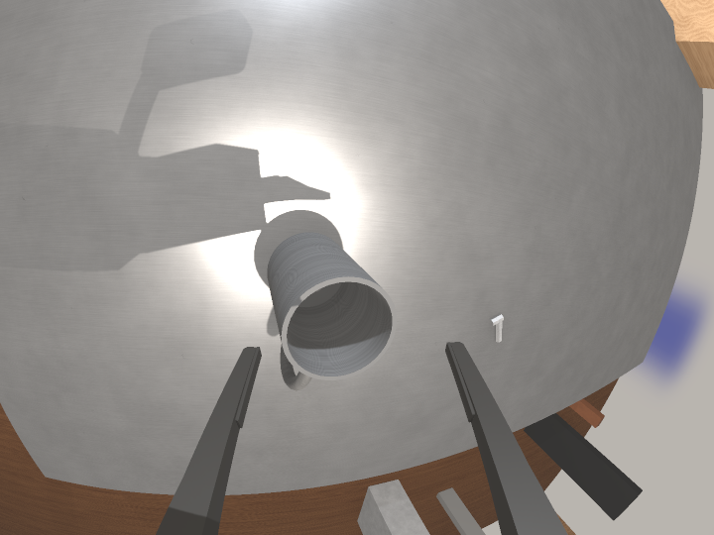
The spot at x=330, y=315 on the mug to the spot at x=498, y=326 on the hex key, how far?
23.2 cm.

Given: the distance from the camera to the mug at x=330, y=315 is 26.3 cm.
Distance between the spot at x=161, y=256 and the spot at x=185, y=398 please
15.1 cm.

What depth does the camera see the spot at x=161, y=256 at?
22.7 cm.

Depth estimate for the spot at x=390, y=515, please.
168.8 cm.

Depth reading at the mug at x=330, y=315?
26.3 cm.

